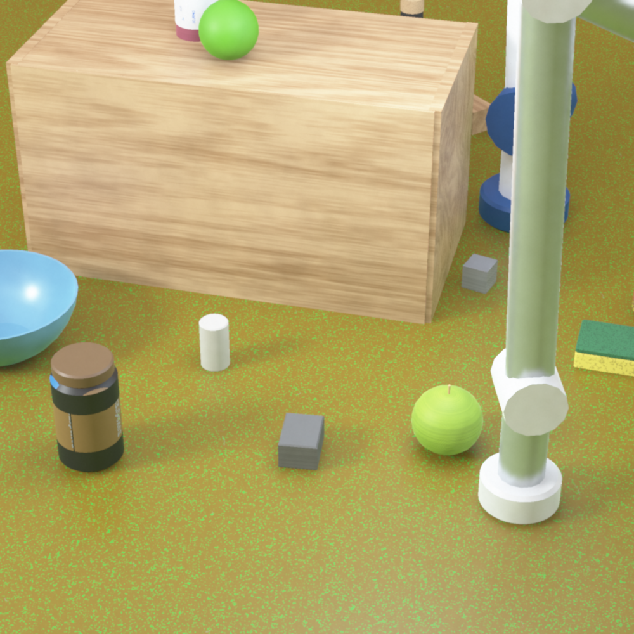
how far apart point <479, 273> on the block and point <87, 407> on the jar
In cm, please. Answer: Approximately 54 centimeters.
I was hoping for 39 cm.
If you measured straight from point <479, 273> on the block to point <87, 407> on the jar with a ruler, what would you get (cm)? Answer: Approximately 54 centimeters.
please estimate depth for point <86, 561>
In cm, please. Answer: Approximately 147 centimeters.
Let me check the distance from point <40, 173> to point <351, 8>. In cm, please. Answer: Approximately 90 centimeters.
